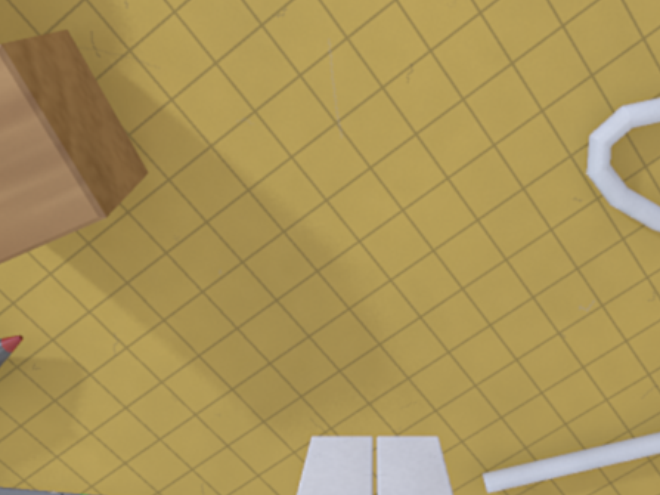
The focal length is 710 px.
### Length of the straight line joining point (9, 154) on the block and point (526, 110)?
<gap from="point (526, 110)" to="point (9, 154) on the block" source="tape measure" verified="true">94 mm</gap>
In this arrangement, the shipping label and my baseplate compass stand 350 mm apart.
94 mm.

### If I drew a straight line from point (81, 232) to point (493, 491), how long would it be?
113 mm.

